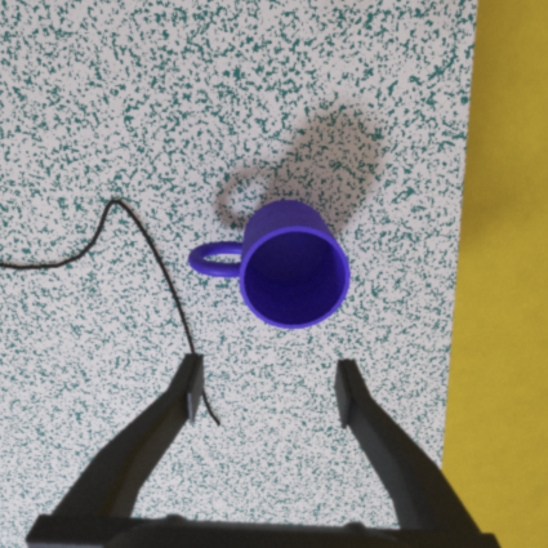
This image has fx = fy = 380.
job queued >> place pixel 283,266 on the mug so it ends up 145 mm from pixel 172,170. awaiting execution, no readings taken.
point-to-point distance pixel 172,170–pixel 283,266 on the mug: 113 mm.
